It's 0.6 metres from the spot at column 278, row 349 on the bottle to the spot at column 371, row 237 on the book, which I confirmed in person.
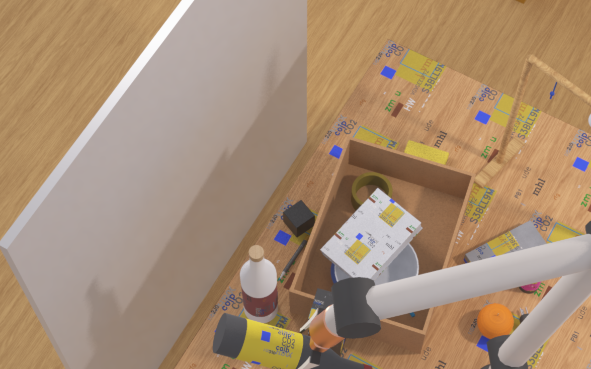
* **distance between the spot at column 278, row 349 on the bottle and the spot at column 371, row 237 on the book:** 0.6 metres
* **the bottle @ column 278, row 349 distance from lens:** 2.7 metres
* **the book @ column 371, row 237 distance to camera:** 3.2 metres
